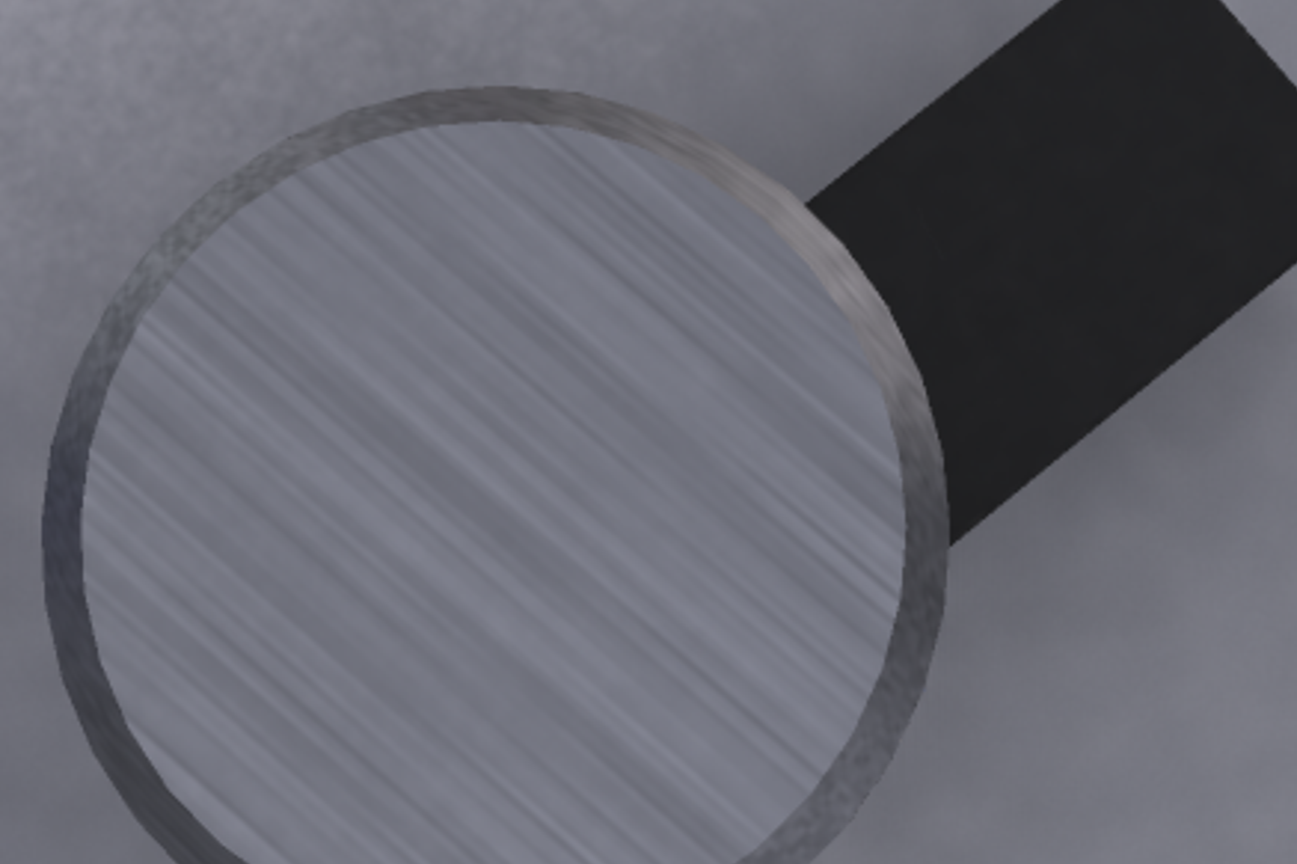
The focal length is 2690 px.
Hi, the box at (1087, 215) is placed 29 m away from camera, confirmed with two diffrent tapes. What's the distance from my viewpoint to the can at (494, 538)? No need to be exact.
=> 21 cm
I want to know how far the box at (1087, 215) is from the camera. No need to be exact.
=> I think there's been a mix-up: it looks like 29 cm, not 29 m.
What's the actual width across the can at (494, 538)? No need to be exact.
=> 7 cm
